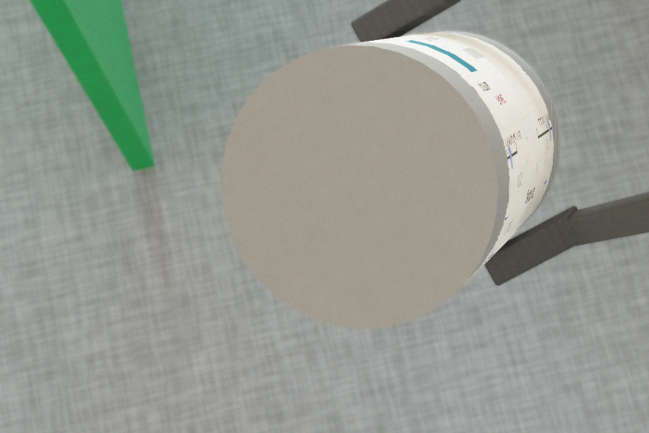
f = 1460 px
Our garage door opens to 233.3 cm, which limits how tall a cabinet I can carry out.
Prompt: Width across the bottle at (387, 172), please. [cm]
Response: ~6 cm.

